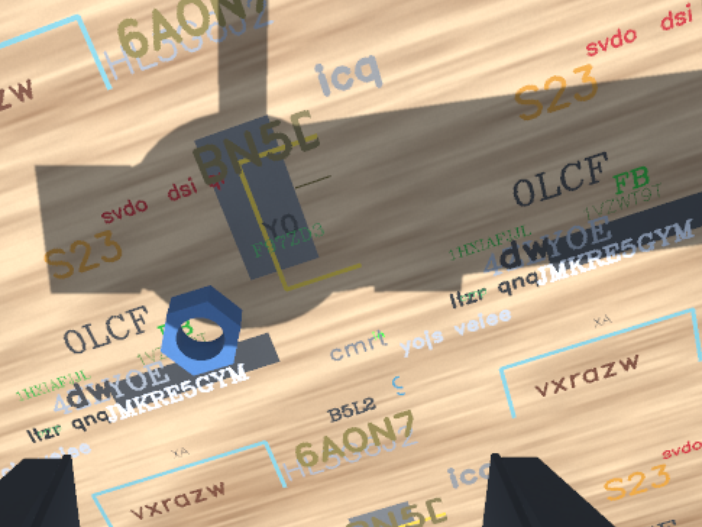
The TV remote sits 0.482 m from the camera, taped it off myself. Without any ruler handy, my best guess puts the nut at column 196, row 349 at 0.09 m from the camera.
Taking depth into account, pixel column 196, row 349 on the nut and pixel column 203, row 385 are 0.02 m apart.
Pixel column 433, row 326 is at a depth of 0.273 m.
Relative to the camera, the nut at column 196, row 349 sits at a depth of 0.259 m.
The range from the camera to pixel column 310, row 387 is 0.278 m.
